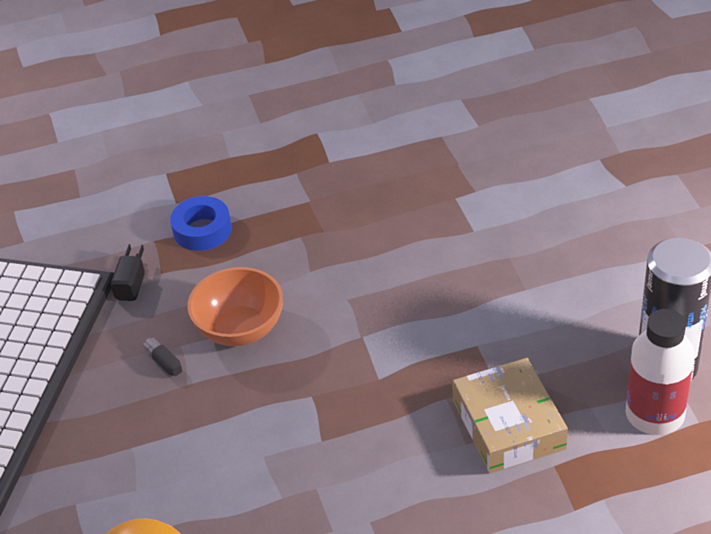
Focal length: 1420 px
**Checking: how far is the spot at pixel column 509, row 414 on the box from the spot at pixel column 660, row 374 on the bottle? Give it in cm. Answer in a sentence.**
I'd say 12.8 centimetres.

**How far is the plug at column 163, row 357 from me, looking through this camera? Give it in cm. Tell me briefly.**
About 125.7 centimetres from the camera.

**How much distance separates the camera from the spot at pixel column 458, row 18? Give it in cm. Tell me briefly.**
161.3 centimetres, roughly.

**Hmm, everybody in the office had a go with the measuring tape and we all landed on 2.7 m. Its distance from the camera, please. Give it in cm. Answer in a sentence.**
It's 270 centimetres.

